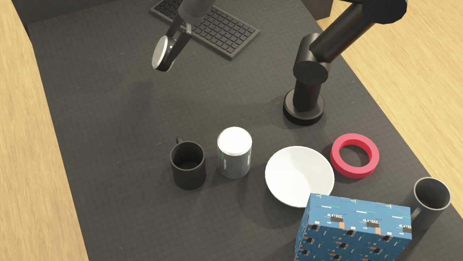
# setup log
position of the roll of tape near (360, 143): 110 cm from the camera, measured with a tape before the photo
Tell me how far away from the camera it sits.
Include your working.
Depth = 110.0 cm (given)
No estimate is needed, so the answer is 110.0 cm.
